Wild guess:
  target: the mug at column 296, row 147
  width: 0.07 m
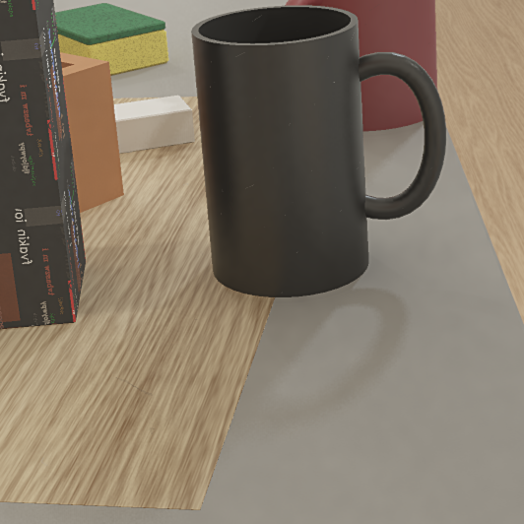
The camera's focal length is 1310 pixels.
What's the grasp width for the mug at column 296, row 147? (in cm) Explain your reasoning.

Distance from the camera ~ 57.3 cm
Endpoints: (203, 158), (445, 137)
Size in the image = sqrt((445 - 203)**2 + (158 - 137)**2) = 243 px
Physical size = distance from the camera * size in the image / focal length = 57.3 * 243 / 1310 = 10.6 cm
